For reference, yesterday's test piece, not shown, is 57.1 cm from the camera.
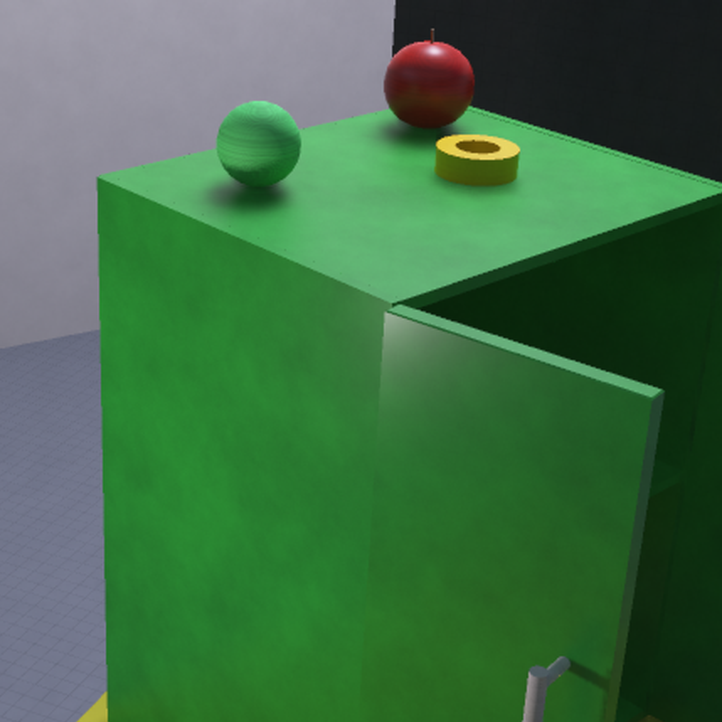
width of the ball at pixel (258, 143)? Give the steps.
Depth ≈ 105.8 cm
Edges: (217, 143), (300, 143)
Size in pixels = 300 - 217 = 83 px
Focal length ≈ 1610 px
True size = depth × size in pixels / focal length = 105.8 × 83 / 1610 = 5.5 cm
